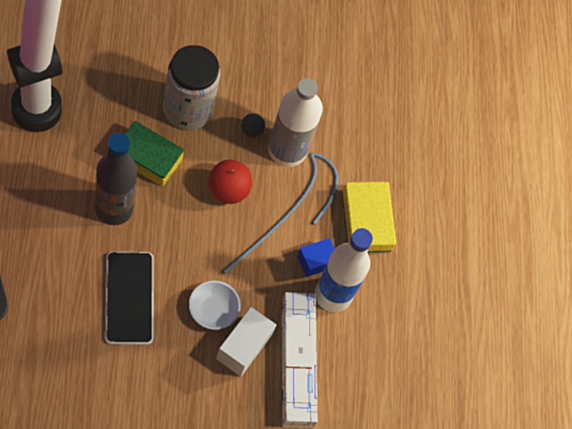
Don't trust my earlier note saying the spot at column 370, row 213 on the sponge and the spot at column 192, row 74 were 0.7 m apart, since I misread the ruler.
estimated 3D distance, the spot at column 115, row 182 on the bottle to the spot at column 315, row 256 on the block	0.3 m
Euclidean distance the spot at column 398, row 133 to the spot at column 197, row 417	0.6 m
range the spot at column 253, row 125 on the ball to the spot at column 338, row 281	0.3 m
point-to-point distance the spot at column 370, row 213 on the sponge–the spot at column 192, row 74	0.4 m
